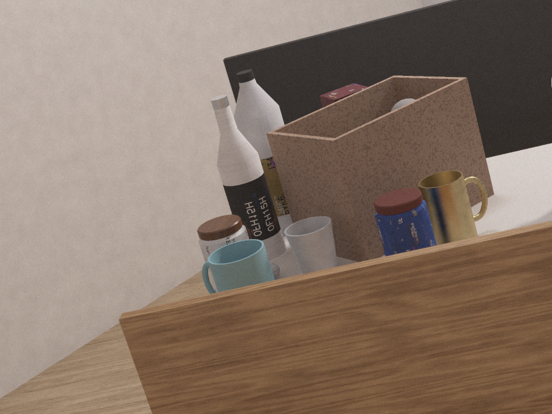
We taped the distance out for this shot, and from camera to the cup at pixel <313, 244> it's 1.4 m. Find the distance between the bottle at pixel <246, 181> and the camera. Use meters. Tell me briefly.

1.52 meters from the camera.

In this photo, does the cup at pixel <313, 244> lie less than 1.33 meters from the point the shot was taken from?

No

